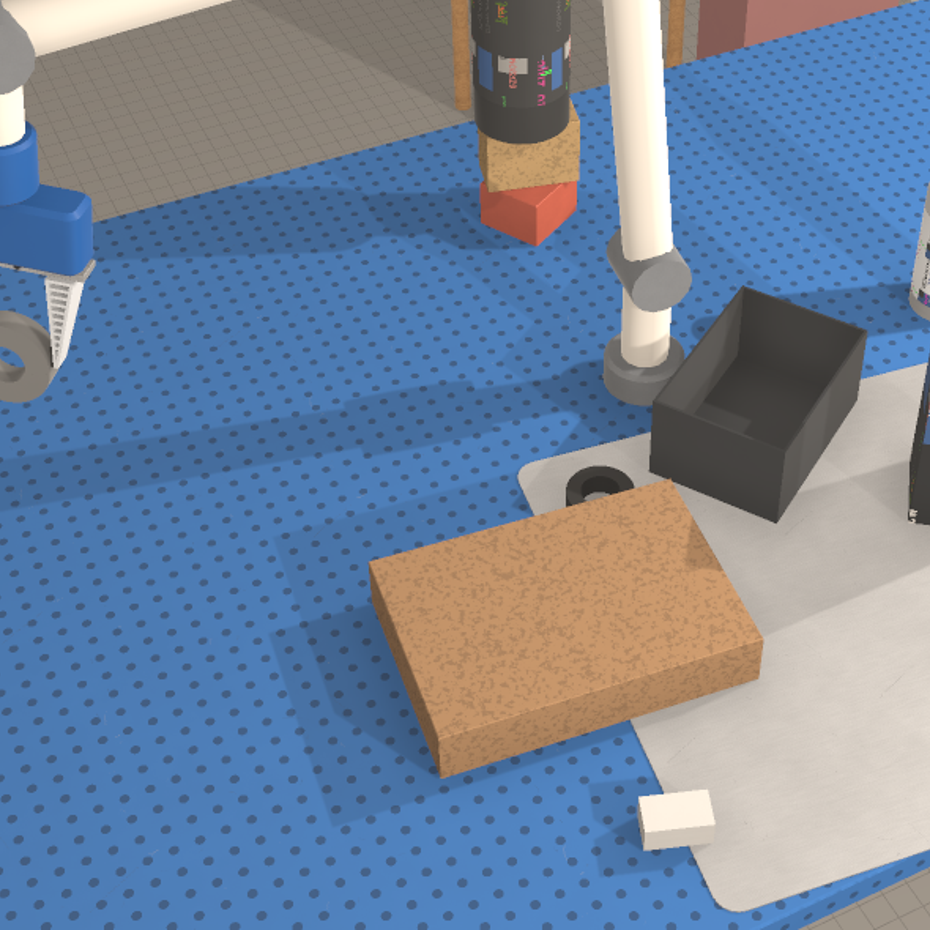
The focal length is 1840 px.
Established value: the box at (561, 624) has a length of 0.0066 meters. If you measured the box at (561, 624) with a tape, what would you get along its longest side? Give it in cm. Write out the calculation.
0.0066 meters can't be right, so I'll go by the picture.
Depth ≈ 134.1 cm
Edges: (399, 672), (722, 570)
Apparent size = √((722 - 399)² + (672 - 570)²) = 339 px
Real size = depth · apparent size / focal length = 134.1 · 339 / 1840 = 24.7 cm
